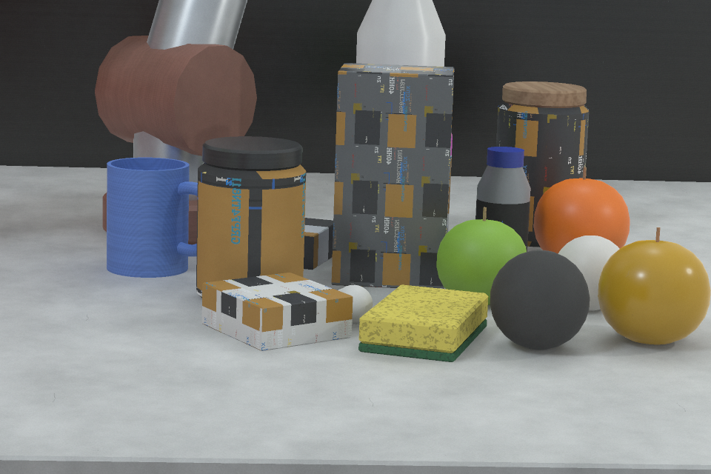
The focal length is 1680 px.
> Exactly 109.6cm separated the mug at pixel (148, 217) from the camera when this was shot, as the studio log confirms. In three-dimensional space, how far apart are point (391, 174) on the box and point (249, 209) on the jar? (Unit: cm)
11.5
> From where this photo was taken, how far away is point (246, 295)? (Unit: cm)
96.1
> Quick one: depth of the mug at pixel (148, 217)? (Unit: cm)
109.6
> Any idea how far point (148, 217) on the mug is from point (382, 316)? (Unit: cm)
22.3
